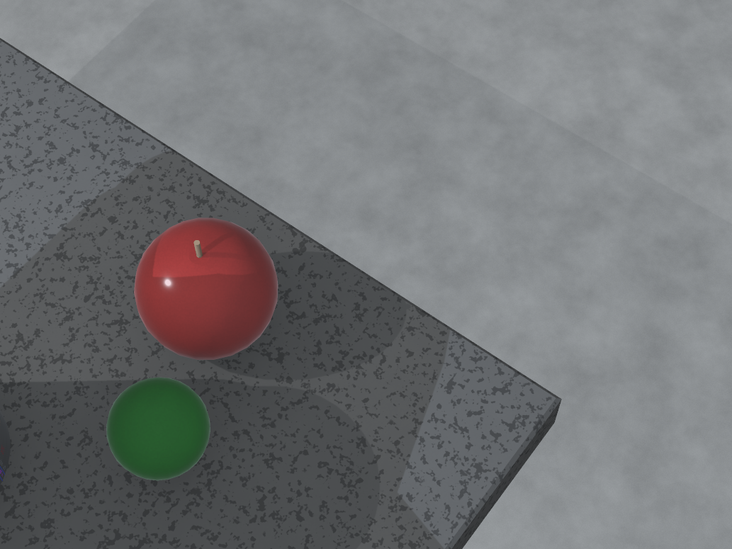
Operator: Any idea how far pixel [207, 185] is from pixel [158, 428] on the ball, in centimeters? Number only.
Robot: 15
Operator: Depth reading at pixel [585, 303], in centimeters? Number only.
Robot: 143.5
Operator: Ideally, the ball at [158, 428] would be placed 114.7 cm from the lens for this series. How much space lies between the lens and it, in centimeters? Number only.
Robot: 53.8
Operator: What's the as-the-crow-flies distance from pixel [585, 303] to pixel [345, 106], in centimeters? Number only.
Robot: 36.7
